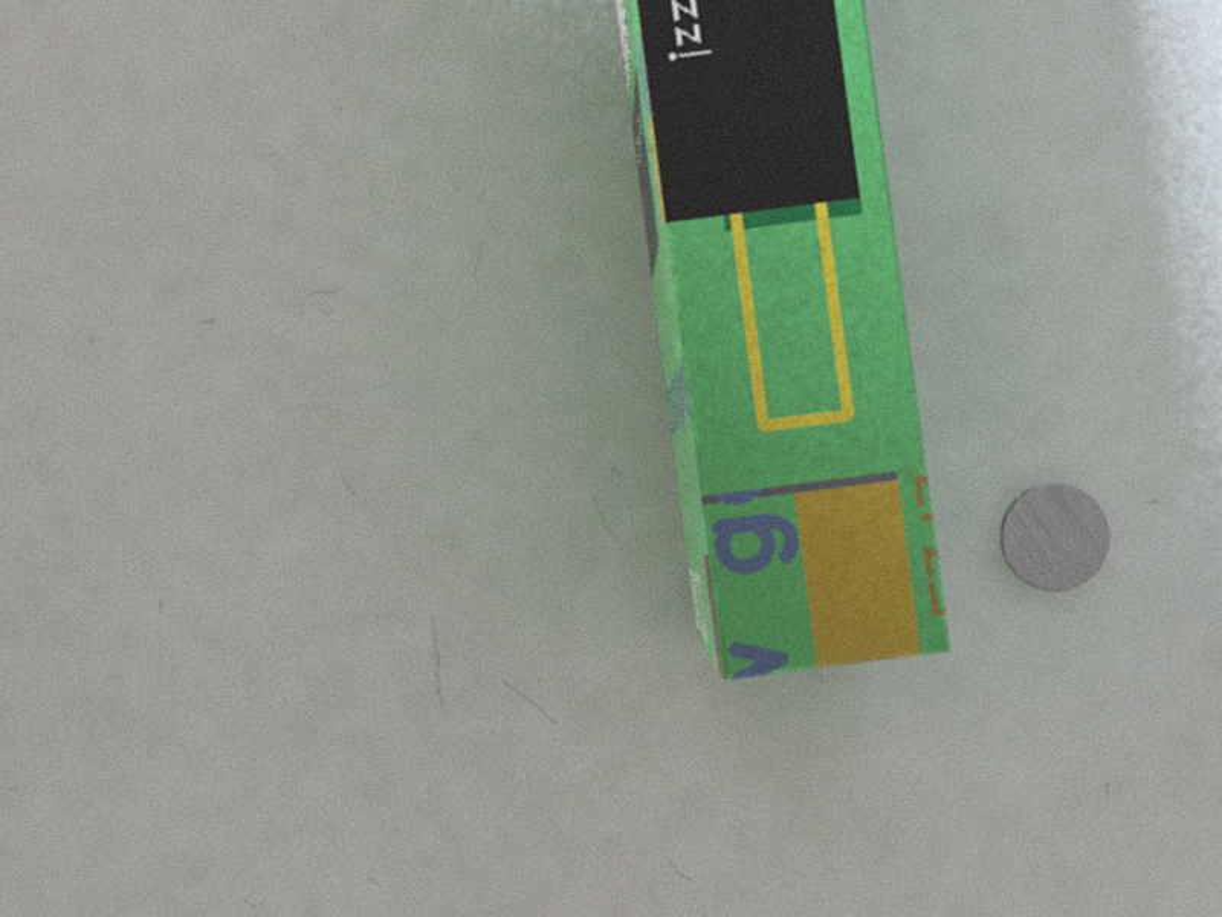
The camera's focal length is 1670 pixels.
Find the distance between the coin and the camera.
roughly 350 millimeters
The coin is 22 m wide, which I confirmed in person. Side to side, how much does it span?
22 m can't be right. It looks like about 22 millimeters.
